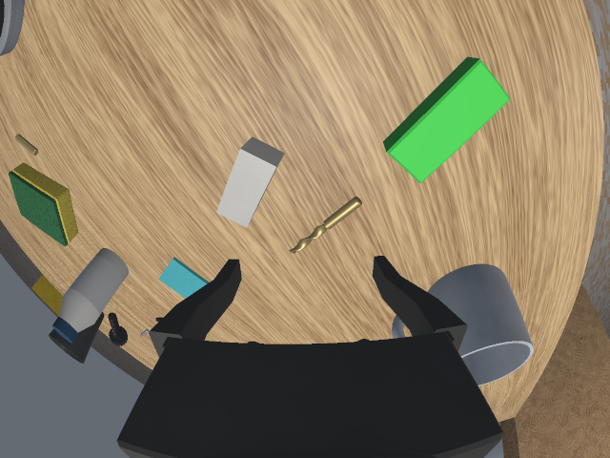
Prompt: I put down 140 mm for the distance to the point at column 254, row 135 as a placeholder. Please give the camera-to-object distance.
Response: 167 mm, roughly.

